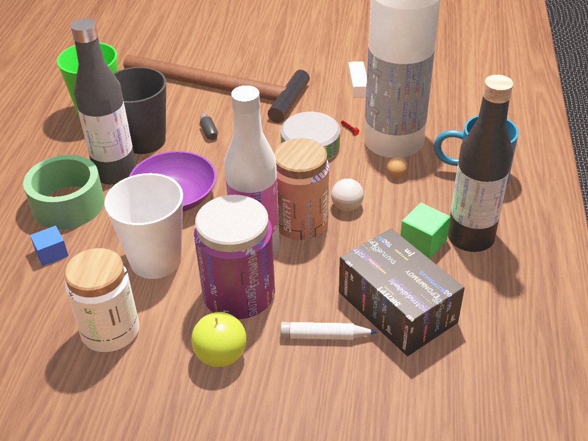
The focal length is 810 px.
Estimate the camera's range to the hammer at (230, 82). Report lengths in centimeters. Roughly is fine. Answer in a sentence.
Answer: The camera is 126 cm from the hammer at (230, 82).
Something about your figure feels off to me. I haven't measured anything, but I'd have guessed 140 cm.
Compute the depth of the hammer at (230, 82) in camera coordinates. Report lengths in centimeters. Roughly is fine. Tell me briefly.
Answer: Looks like 126 cm.
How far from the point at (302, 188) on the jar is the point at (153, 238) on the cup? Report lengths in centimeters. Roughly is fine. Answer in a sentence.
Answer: I get 18 cm.
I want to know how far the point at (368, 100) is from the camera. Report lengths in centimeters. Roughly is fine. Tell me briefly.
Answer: Somewhere near 112 cm.
